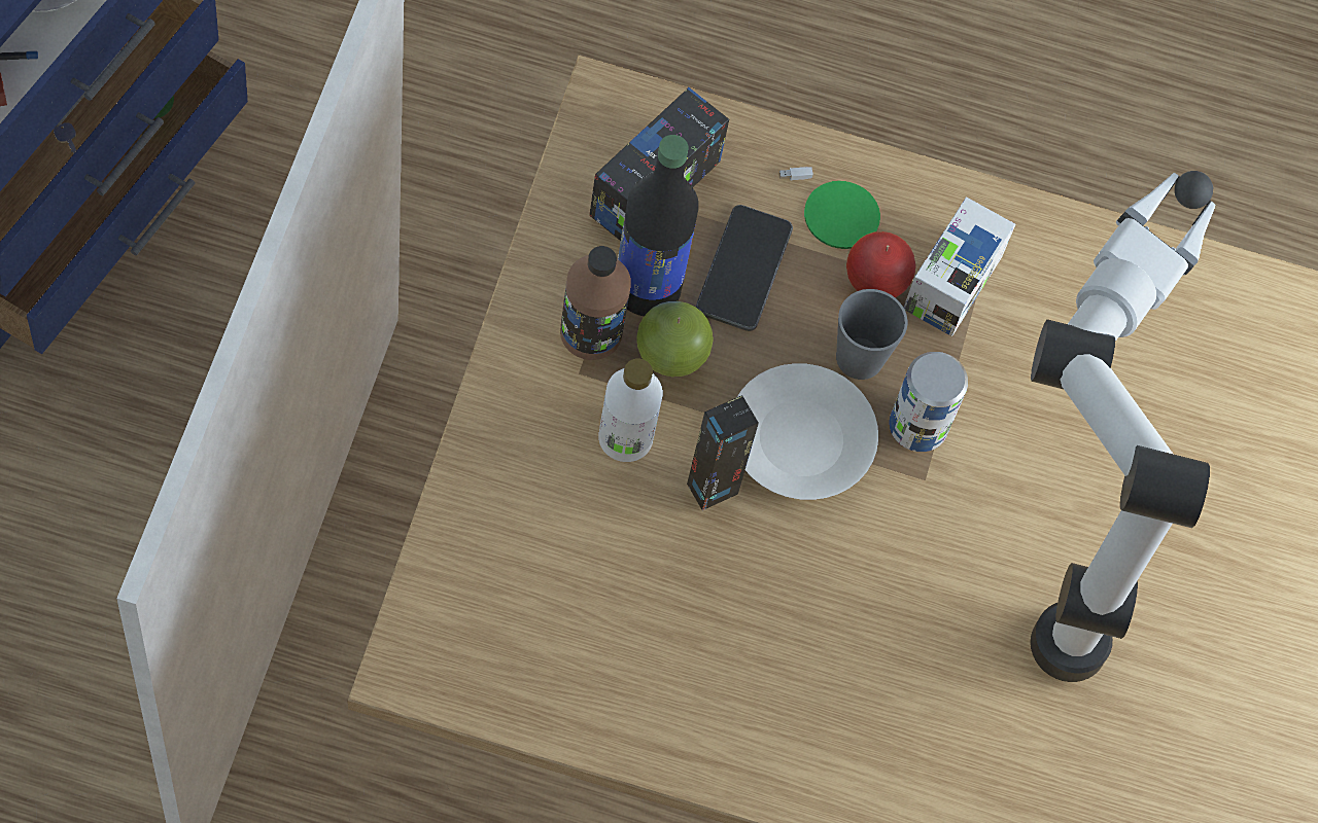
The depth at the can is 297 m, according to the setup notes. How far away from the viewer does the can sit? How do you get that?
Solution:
297 m can't be right, so I'll go by the picture.
Real size ≈ 6.3 cm
Edges: (900, 390), (956, 413)
Apparent size = √((956 - 900)² + (413 - 390)²) = 61 px
Focal length ≈ 2790 px
Distance from the camera = focal length · real size / apparent size = 2790 · 6.3 / 61 = 288.1 cm
